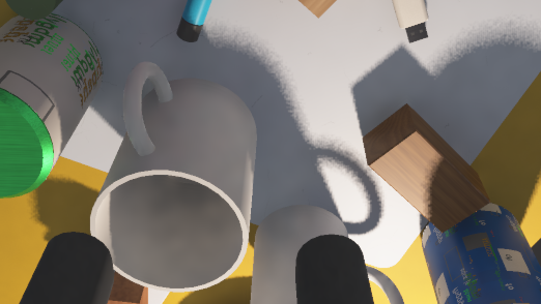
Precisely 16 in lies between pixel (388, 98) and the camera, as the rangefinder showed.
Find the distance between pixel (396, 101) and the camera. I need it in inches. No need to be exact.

16 in

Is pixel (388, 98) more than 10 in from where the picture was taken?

yep

